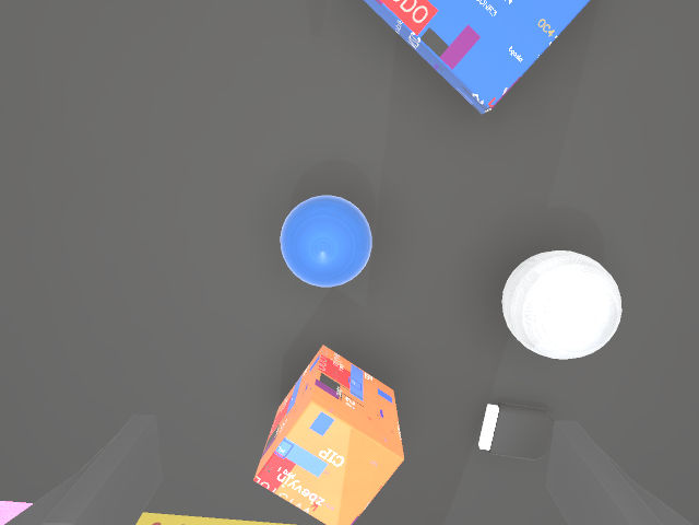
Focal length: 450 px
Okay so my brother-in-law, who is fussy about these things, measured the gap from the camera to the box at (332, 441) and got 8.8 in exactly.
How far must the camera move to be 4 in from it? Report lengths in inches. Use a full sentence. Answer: That would be 4.8 in.
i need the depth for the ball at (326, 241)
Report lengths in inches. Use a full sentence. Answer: Along the camera's viewing axis, the ball at (326, 241) is 9 in out.
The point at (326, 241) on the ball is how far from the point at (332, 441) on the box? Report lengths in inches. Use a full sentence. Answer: The straight-line distance between the point at (332, 441) on the box and the point at (326, 241) on the ball is 3.9 in.
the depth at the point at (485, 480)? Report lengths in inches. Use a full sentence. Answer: The distance between the lens and the point at (485, 480) is 12.2 in.
